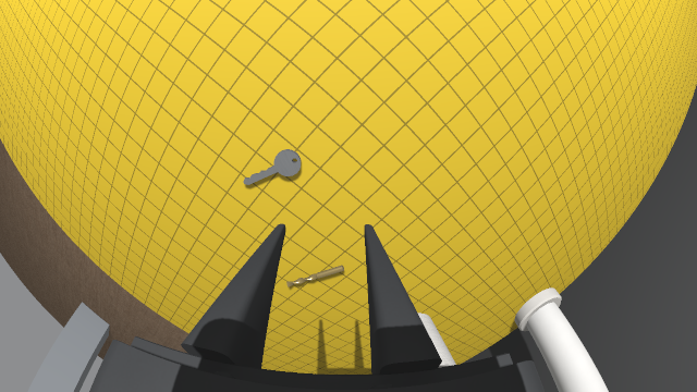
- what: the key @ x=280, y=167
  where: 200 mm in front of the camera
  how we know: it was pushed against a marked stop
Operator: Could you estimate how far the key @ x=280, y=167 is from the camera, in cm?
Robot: The answer is 20 cm.
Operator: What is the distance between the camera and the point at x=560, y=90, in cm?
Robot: 17.7 cm.
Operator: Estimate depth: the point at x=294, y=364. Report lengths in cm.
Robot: It's 35 cm away.
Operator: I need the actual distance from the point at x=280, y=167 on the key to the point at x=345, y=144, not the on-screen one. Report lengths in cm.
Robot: It comes to 5.5 cm.
